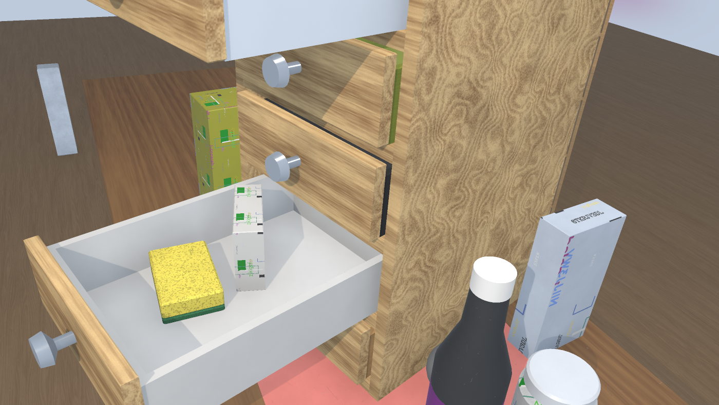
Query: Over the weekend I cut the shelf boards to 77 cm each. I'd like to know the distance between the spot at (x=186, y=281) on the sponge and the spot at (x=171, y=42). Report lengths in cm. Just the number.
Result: 25.5
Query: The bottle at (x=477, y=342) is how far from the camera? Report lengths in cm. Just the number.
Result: 40
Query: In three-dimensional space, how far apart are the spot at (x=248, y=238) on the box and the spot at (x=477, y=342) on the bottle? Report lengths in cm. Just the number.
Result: 22.6
